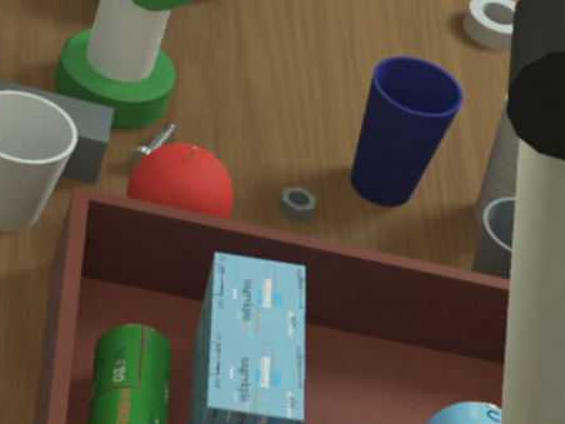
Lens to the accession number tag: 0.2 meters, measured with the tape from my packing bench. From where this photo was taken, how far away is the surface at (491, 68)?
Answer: 2.36 meters.
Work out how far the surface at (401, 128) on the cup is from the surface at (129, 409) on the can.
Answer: 0.39 meters.
